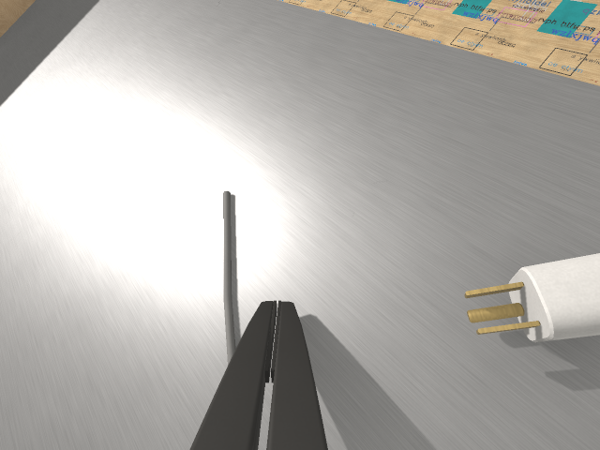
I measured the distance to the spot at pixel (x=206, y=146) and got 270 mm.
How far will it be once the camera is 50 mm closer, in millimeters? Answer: 220
